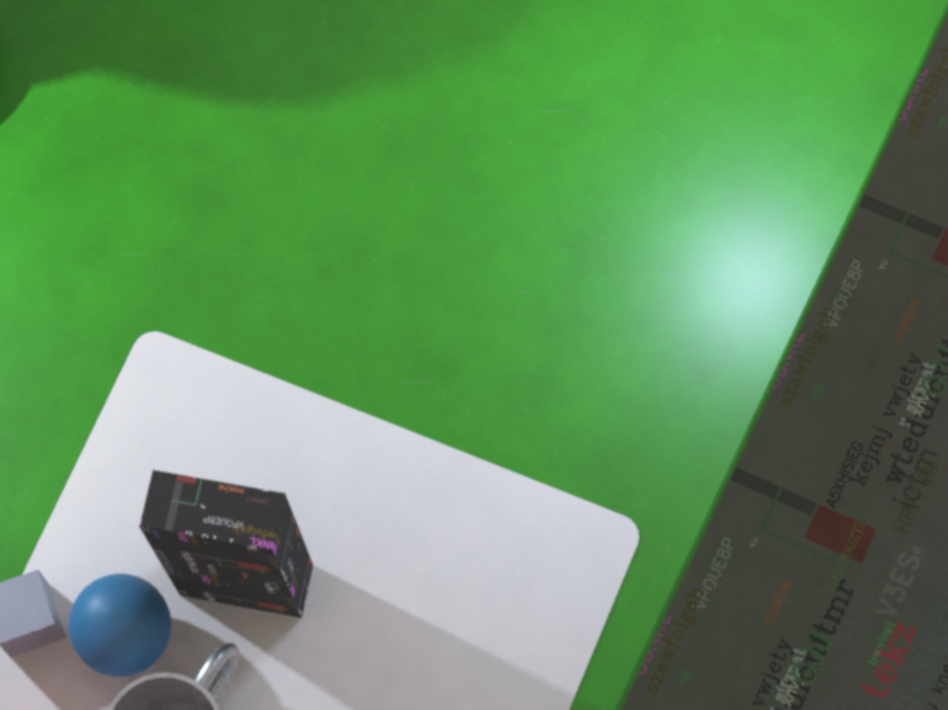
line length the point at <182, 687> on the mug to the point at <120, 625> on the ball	0.06 meters
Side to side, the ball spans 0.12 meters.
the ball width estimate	0.12 meters
